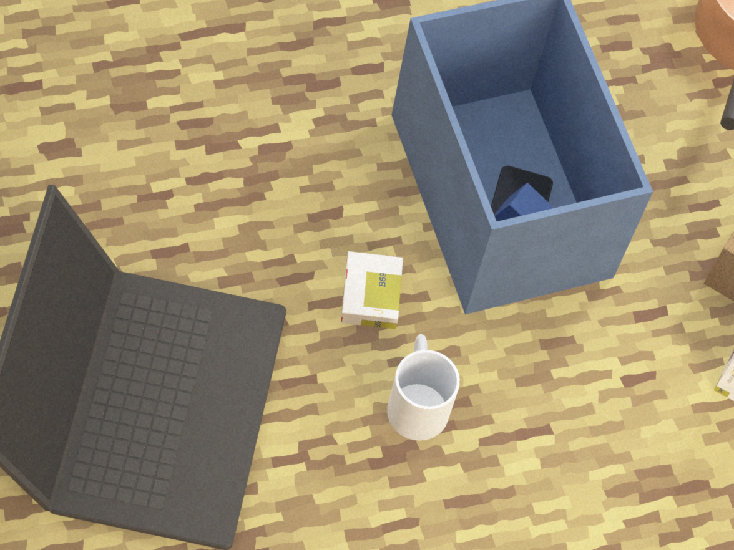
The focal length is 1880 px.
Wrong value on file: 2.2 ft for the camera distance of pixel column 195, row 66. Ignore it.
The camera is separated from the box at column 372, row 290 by 7.5 ft.
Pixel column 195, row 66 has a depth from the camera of 8.1 ft.
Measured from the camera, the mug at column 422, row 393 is 7.4 ft away.
